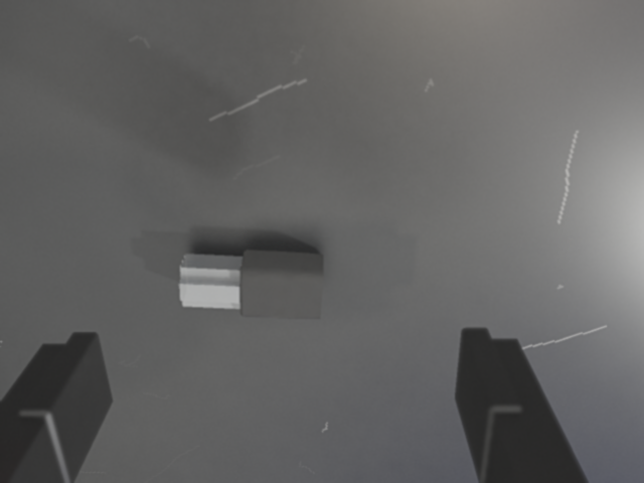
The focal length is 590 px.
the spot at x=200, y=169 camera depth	0.14 m
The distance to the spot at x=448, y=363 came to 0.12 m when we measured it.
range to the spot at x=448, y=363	0.12 m
